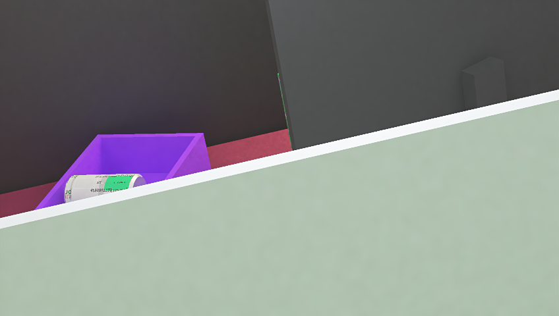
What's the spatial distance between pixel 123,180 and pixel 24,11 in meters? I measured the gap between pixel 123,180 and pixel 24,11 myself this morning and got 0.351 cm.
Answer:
I think there's been a mix-up: it looks like 0.351 m, not 0.351 cm.
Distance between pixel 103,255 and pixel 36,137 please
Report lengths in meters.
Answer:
1.104 m.
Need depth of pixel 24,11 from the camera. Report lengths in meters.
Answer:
2.138 m.
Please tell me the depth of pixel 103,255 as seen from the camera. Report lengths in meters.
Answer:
1.177 m.
